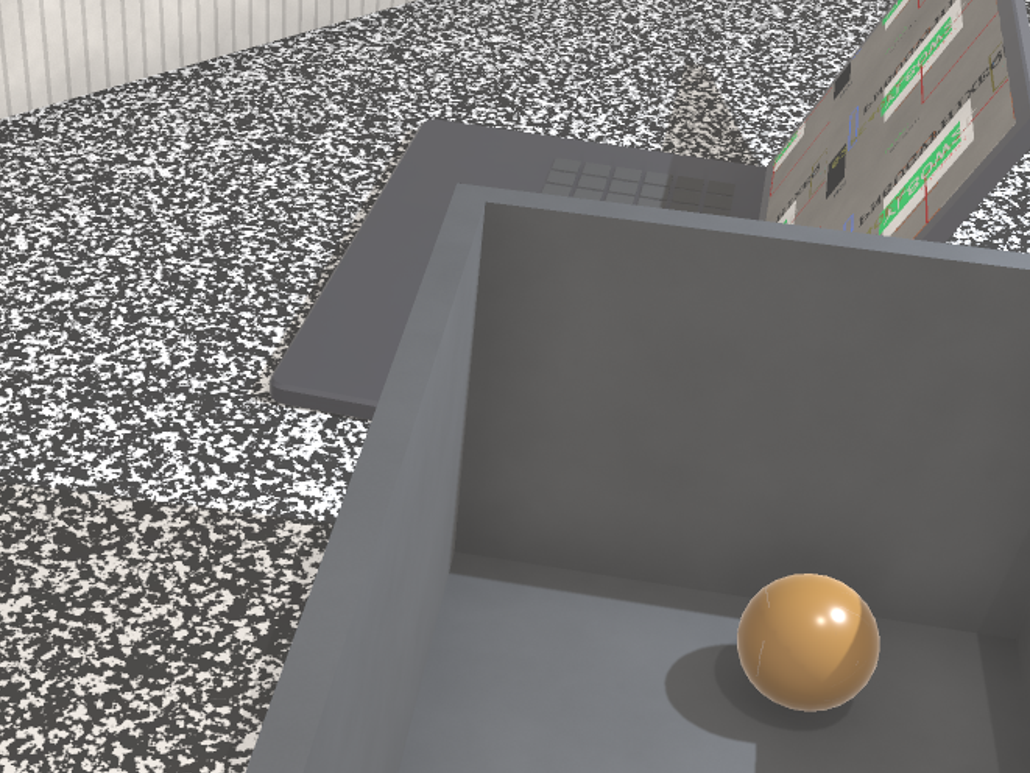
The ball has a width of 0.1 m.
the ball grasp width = 0.1 m
